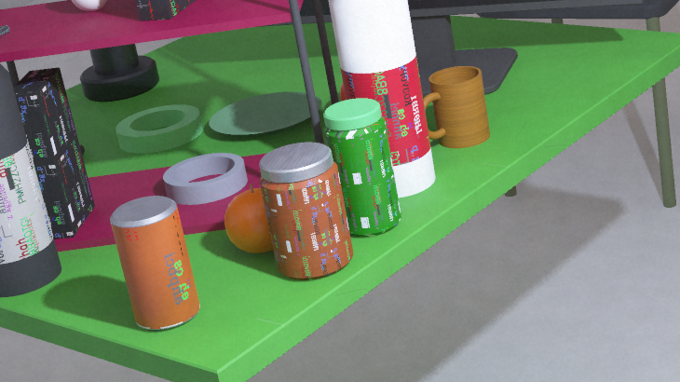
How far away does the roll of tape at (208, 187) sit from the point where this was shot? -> 1.66 m.
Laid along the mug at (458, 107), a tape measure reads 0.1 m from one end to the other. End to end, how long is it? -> 0.1 m.
